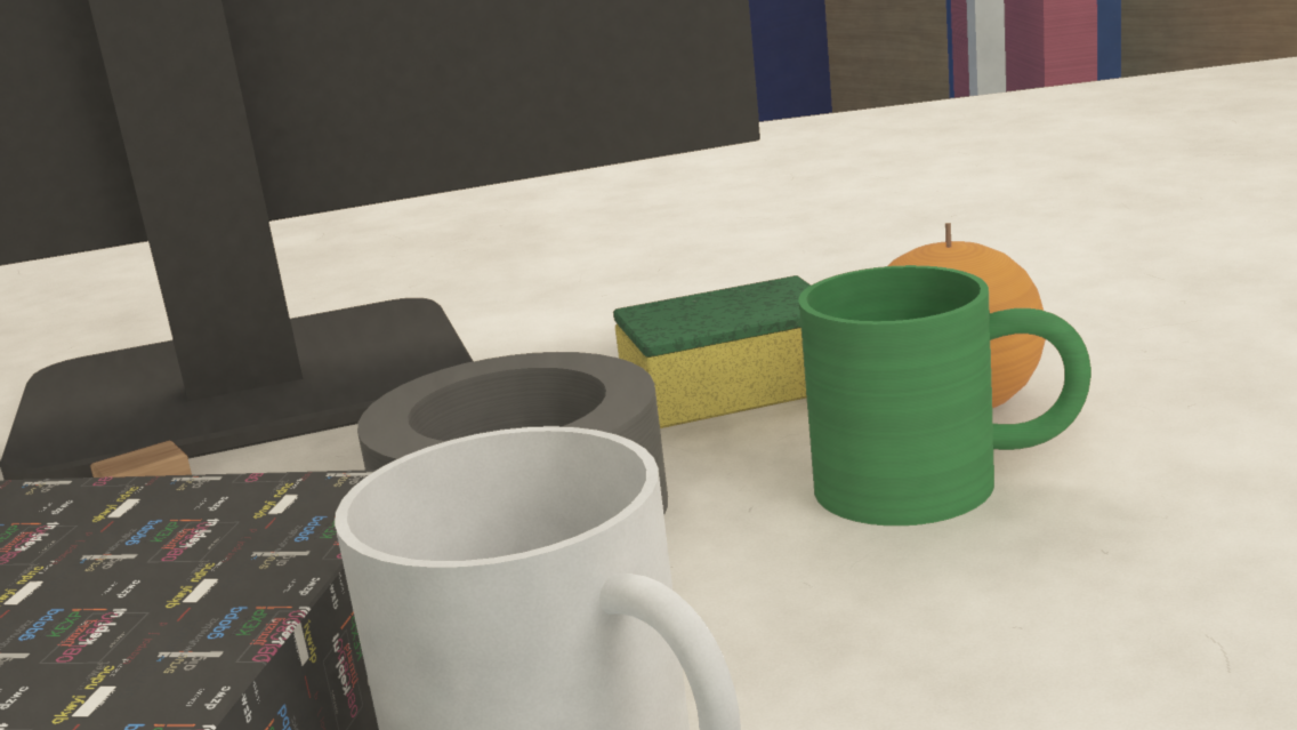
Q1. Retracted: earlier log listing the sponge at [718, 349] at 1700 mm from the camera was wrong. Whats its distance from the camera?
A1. 636 mm.

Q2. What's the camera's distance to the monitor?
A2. 709 mm.

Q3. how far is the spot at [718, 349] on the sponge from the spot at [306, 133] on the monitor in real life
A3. 241 mm.

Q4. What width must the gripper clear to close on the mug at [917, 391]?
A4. 104 mm.

